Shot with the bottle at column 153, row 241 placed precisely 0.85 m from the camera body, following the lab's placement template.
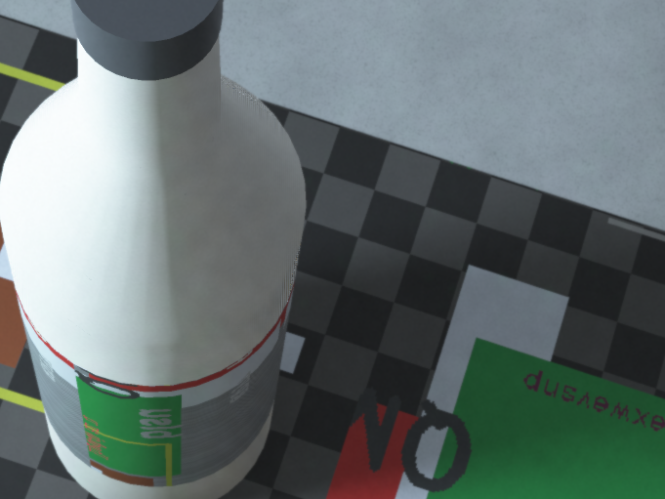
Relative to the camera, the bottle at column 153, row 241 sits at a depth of 0.85 m.
